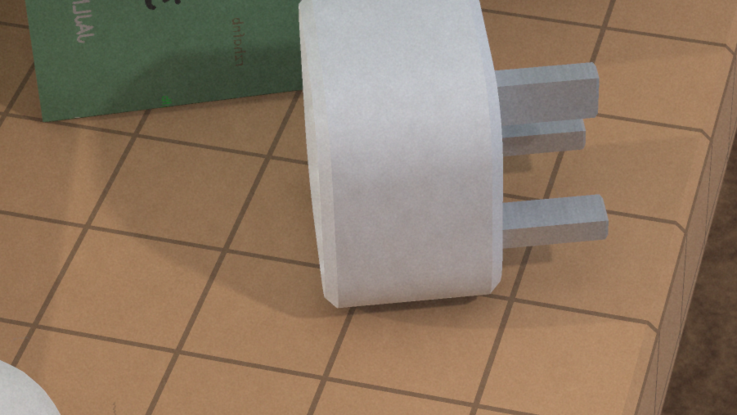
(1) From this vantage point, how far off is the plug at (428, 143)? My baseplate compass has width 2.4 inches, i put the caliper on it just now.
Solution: approx. 15.3 inches
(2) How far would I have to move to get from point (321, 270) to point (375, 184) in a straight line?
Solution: approx. 1.1 inches
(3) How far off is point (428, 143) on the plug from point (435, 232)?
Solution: approx. 0.7 inches
